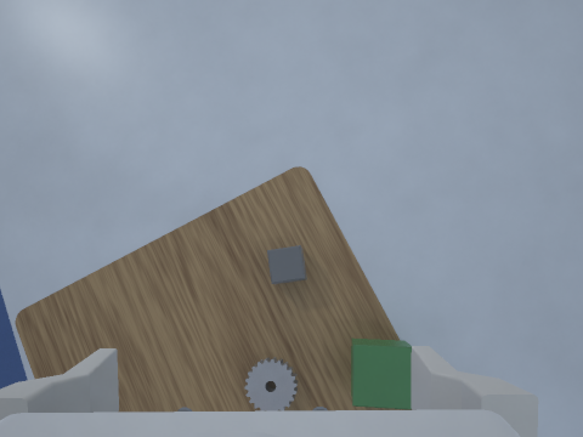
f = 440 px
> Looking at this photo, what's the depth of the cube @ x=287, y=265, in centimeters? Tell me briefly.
Roughly 36.8 cm.
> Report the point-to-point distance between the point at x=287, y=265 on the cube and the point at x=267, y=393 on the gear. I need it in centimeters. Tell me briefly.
Just about 10.8 cm.
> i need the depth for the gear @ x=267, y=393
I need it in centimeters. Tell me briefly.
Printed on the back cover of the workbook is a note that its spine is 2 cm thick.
Estimated at 36.8 cm.
